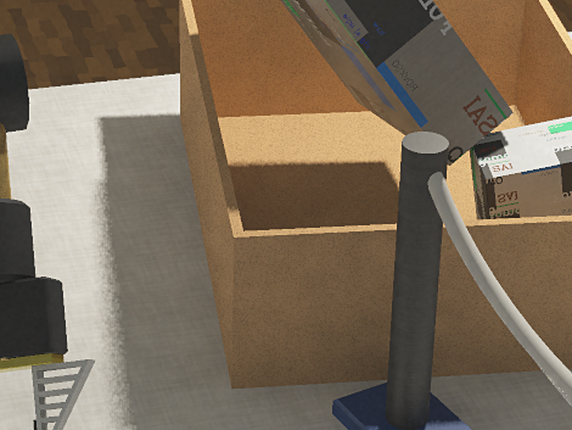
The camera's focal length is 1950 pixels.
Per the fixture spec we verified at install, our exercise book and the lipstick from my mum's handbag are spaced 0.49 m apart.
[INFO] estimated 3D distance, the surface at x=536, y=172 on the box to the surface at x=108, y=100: 0.48 m
